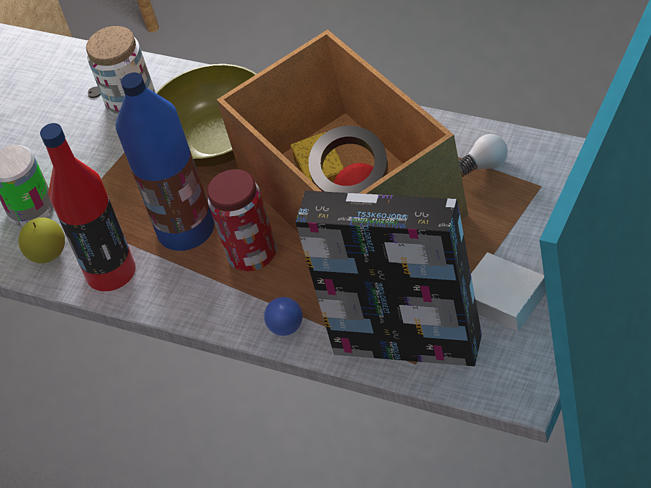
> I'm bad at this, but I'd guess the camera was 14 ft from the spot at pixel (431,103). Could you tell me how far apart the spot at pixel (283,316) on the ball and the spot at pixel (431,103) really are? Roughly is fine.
About 4 ft.
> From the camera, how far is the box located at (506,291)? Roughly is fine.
8 ft from the camera.
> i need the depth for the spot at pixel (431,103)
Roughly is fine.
I'd say 12 ft.
